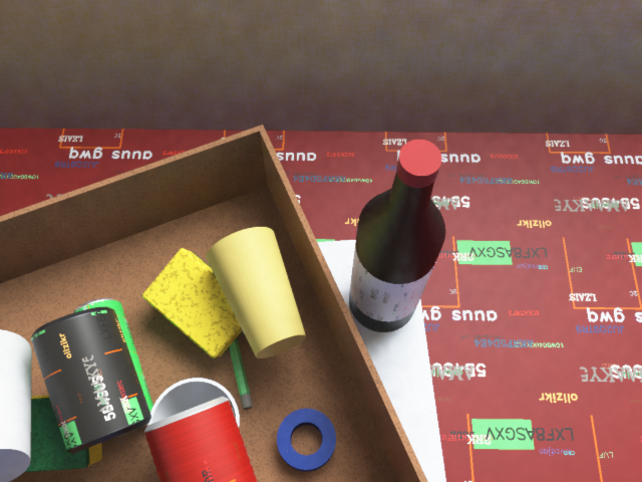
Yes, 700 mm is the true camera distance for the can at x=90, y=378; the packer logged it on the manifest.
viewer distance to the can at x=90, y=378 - 700 mm
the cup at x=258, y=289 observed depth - 791 mm
